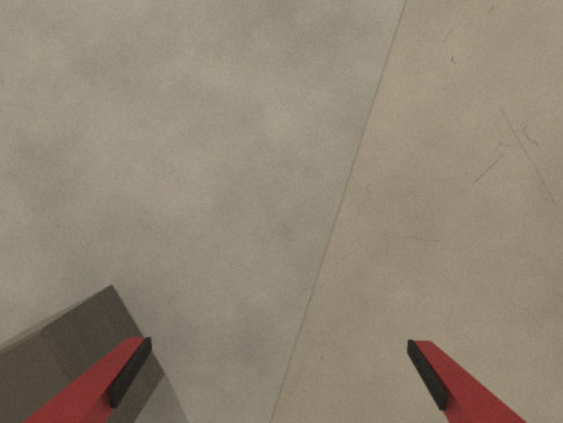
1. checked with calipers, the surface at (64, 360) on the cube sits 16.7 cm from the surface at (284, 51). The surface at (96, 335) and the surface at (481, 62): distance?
22.4 cm
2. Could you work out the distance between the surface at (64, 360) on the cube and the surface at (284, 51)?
16.7 cm
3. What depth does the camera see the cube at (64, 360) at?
14.6 cm
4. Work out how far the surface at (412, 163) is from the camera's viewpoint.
18.8 cm
